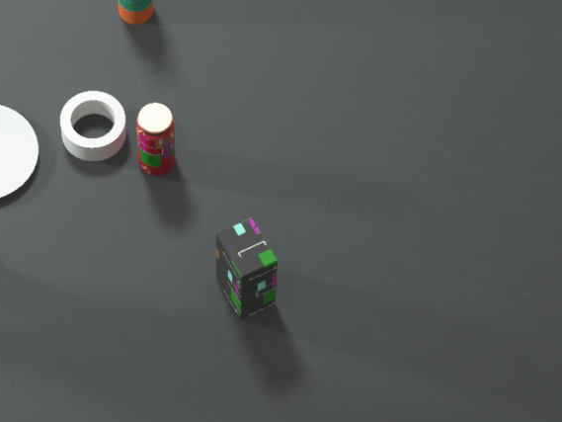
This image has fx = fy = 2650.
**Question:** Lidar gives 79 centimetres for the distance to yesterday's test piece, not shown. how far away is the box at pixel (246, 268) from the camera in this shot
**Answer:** Approximately 421 centimetres.

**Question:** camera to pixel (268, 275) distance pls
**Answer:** Approximately 425 centimetres.

